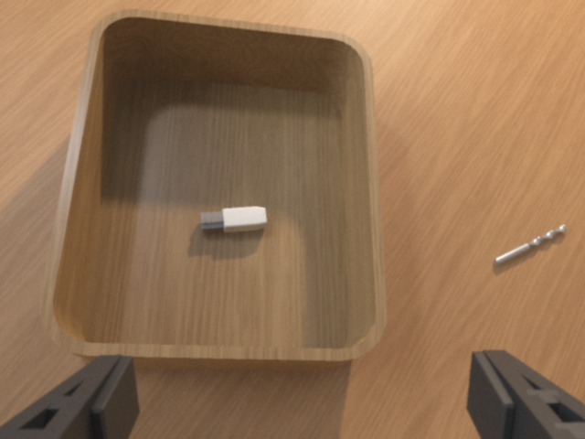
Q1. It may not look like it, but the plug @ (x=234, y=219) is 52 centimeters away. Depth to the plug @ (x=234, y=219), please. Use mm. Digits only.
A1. 520

